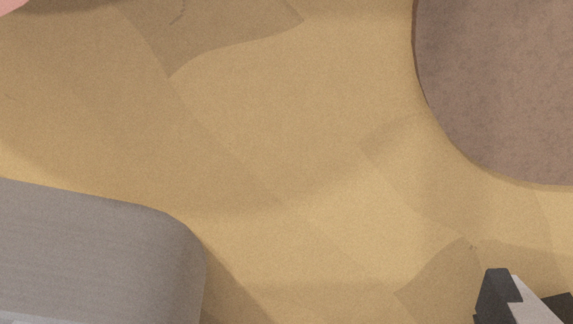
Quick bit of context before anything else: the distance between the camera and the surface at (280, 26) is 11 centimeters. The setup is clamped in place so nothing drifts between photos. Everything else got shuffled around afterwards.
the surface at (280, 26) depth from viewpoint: 11 centimeters
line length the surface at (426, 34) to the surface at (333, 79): 2 centimeters
